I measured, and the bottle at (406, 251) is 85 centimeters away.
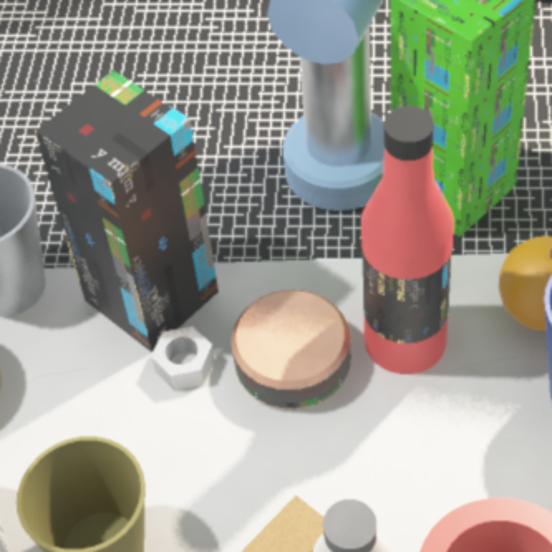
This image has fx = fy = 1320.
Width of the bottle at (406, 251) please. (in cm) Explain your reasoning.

Distance from the camera ≈ 85.0 cm (from the question)
Endpoints: (362, 240), (451, 240)
Span in pixels = 451 - 362 = 89 px
Real span = distance from the camera * span in pixels / focal length = 85.0 * 89 / 1320 = 5.7 cm
